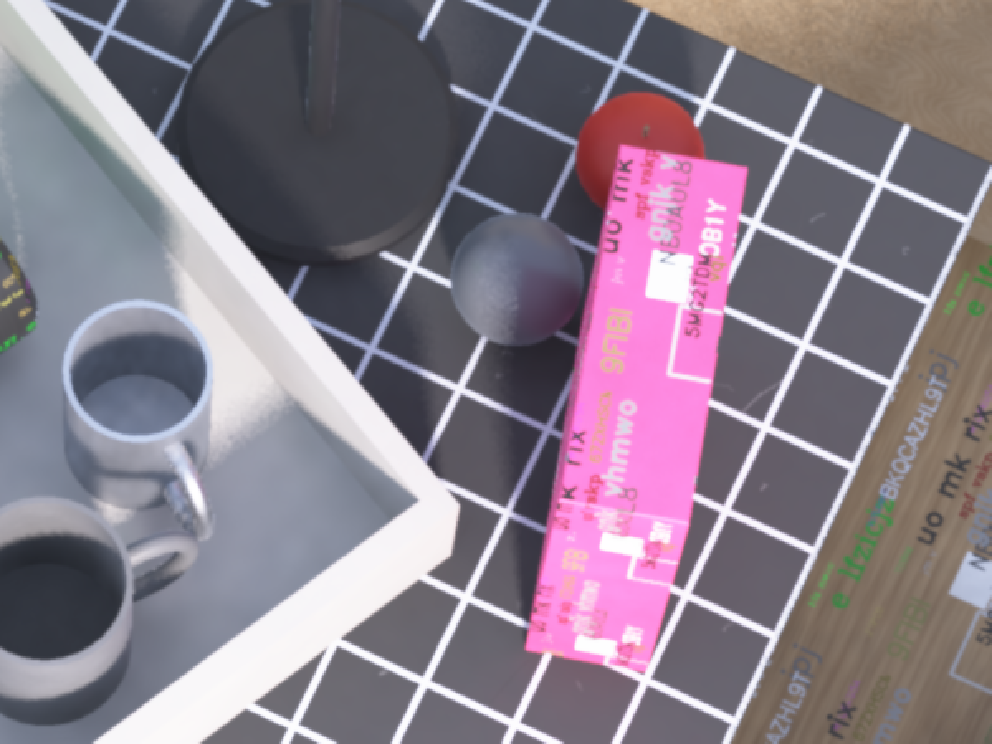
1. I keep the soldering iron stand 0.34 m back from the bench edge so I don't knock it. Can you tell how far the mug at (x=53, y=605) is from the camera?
About 2.92 m.
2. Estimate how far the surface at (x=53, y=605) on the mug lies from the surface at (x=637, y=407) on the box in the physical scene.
About 0.33 m.
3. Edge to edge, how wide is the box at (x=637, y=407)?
About 0.06 m.
